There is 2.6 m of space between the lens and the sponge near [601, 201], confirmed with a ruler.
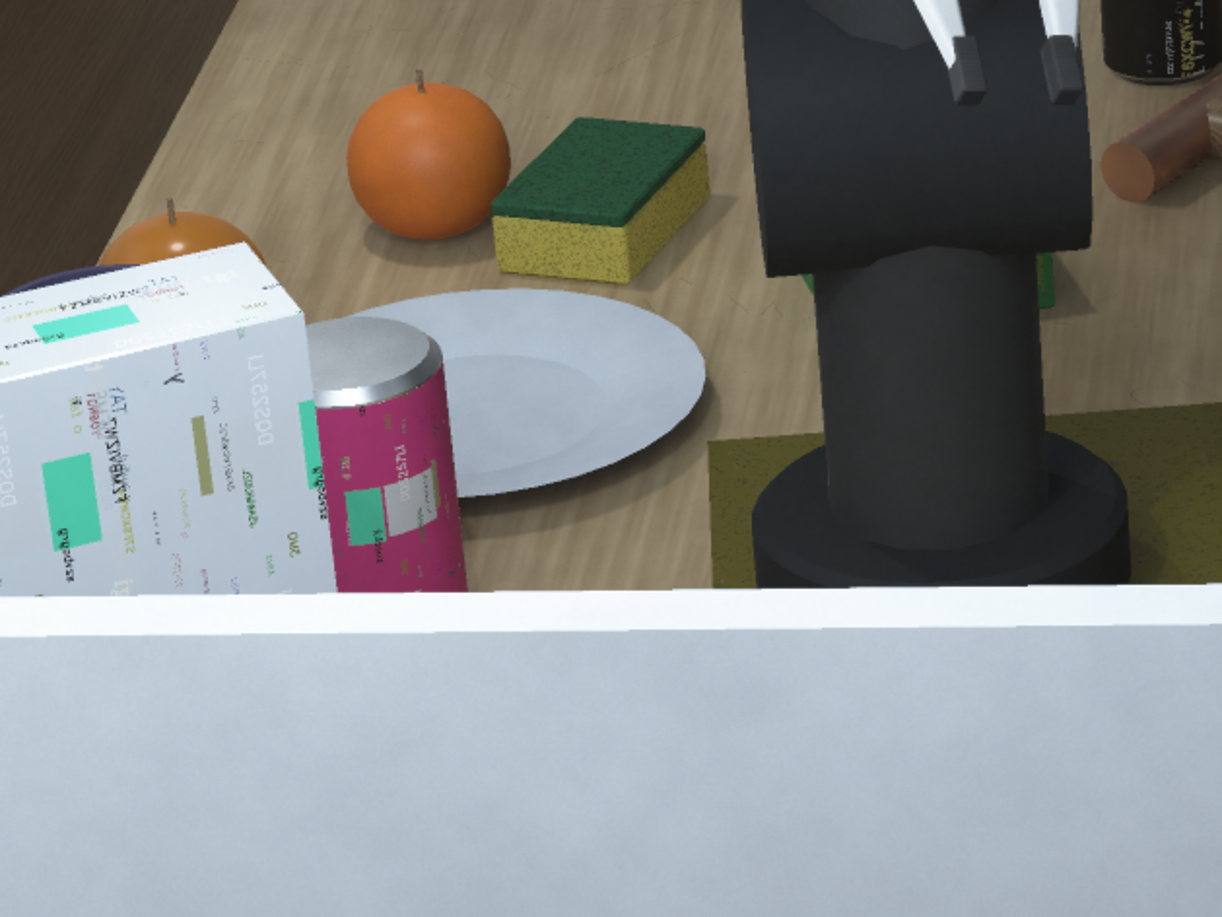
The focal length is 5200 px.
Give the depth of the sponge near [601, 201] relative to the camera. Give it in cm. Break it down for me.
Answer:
Distance ≈ 260.0 cm (from the question)
There's nothing to calculate: the depth is 260.0 cm.
